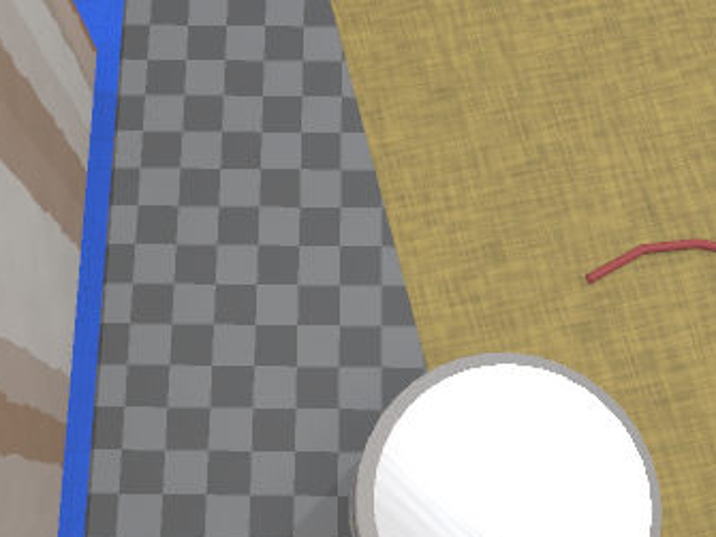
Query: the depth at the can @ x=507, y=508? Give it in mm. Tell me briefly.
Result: Somewhere near 196 mm.
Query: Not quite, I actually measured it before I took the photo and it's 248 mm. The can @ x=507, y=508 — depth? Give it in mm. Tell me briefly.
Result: It's 248 mm.
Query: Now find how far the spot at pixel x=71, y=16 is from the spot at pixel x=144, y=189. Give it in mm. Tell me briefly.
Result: It comes to 1007 mm.
